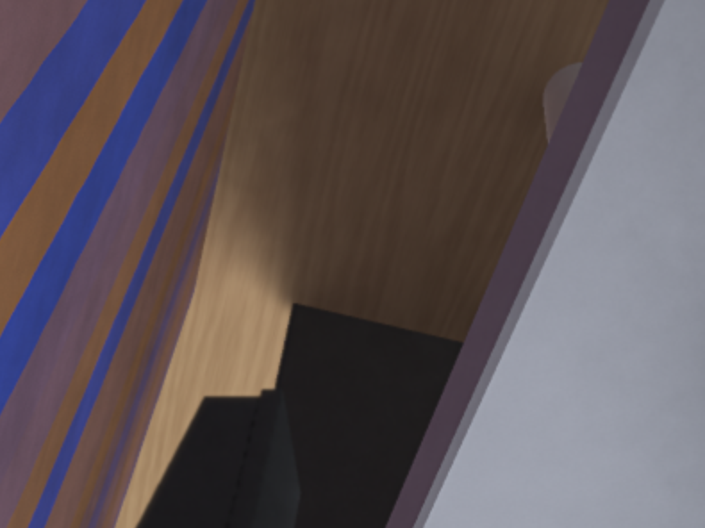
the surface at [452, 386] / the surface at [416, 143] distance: 93.2 centimetres
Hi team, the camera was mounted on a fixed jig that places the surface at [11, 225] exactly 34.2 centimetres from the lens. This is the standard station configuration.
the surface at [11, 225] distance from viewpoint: 34.2 centimetres
